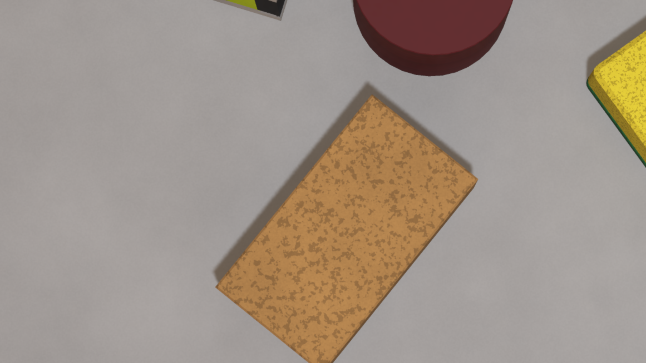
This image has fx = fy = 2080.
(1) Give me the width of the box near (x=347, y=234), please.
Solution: Approx. 5.1 cm.
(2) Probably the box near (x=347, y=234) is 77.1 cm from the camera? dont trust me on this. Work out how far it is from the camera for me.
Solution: Approx. 77.3 cm.
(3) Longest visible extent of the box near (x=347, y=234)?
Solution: Approx. 9.3 cm.
